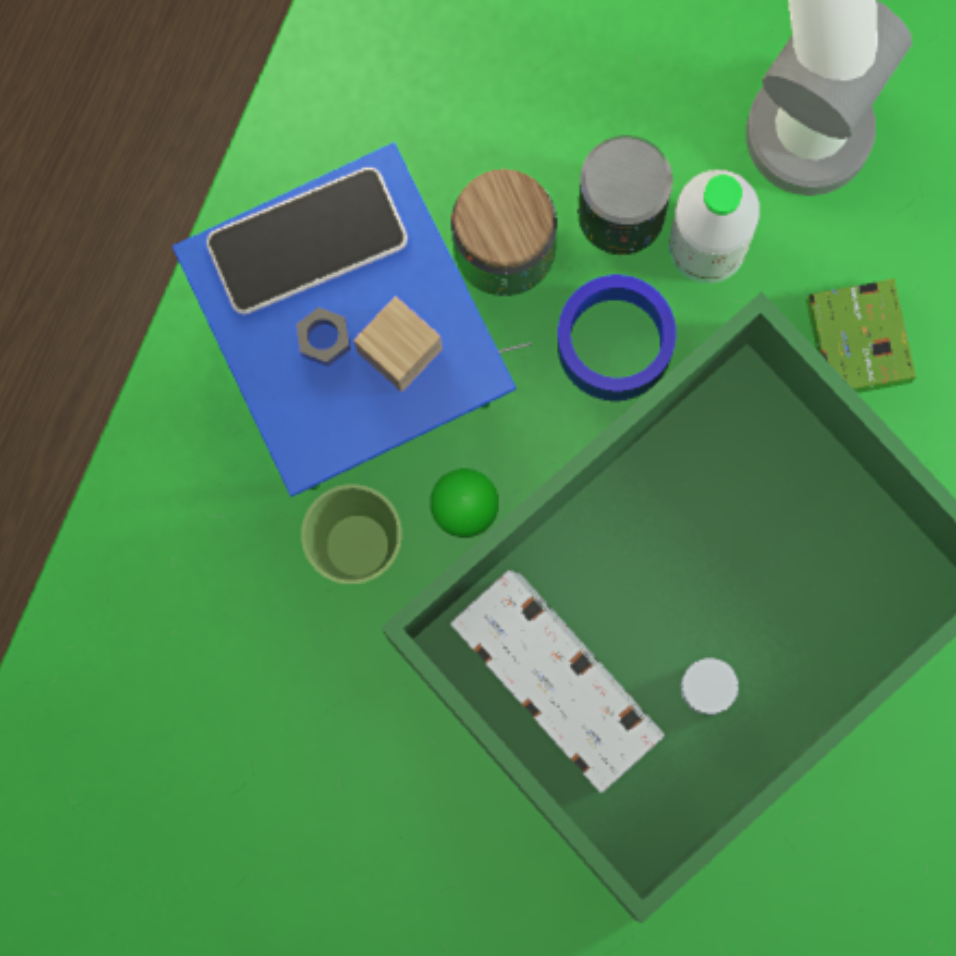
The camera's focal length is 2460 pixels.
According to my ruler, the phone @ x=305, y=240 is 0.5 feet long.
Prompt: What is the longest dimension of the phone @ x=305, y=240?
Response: 0.5 feet

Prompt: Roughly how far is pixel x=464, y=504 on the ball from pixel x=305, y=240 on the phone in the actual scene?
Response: 0.8 feet

